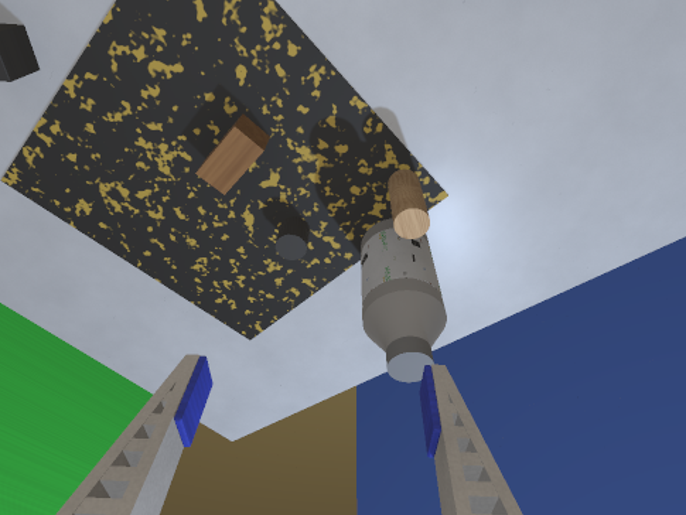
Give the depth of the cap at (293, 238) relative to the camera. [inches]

13.3

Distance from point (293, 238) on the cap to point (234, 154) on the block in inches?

3.1

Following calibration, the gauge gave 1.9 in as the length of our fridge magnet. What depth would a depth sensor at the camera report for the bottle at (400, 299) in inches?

11.1

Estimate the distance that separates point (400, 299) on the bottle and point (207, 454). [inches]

71

